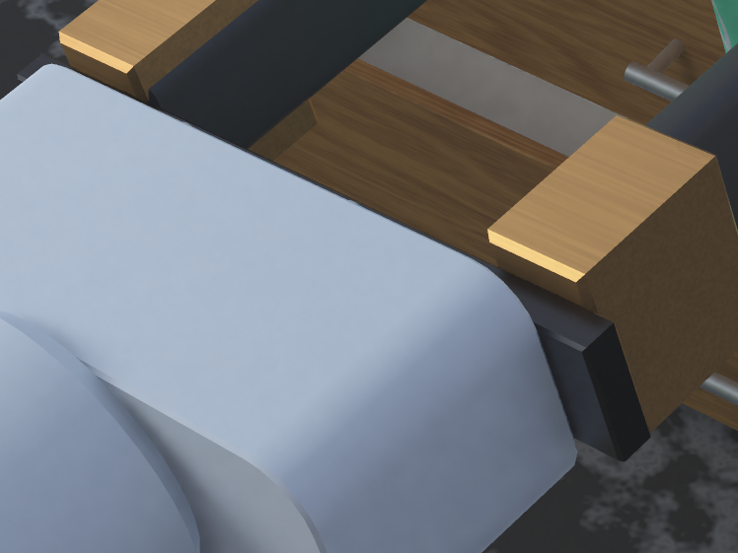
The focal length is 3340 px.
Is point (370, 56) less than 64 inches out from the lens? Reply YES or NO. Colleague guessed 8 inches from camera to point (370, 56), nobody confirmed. NO.
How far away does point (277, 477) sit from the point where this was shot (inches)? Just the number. 15
